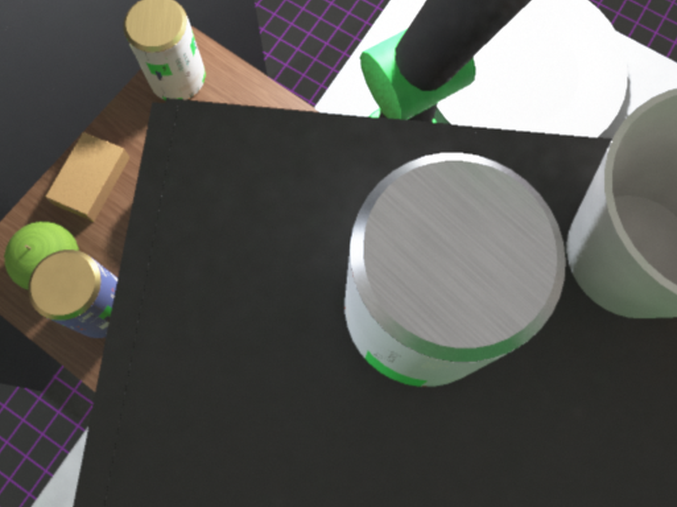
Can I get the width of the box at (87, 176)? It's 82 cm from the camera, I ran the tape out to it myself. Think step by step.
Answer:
Depth ≈ 82.0 cm (your figure)
Edges: (65, 163), (111, 189)
Span in pixels = √((111 - 65)² + (189 - 163)²) = 53 px
Focal length ≈ 730 px
Real span = depth × span in pixels / focal length = 82.0 × 53 / 730 = 6.0 cm
